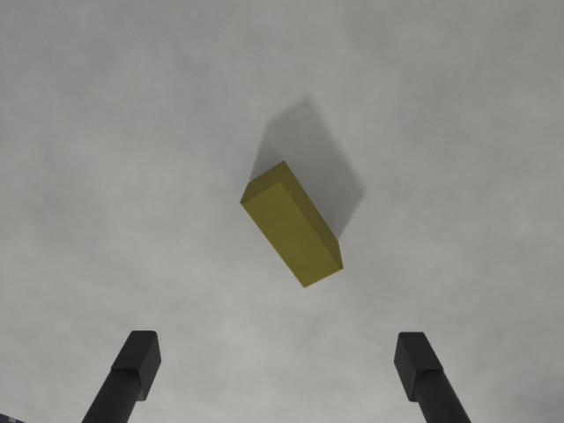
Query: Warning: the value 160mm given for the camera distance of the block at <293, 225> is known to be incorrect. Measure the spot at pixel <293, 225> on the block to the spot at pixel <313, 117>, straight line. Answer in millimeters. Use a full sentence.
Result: The vector from the spot at pixel <293, 225> on the block to the spot at pixel <313, 117> has a length of 66mm.
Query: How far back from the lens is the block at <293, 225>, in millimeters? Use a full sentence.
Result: Measured from the camera, the block at <293, 225> is 195mm away.
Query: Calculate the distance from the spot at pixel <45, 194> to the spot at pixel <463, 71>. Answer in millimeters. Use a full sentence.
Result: The 3D distance between the spot at pixel <45, 194> and the spot at pixel <463, 71> comes to 274mm.
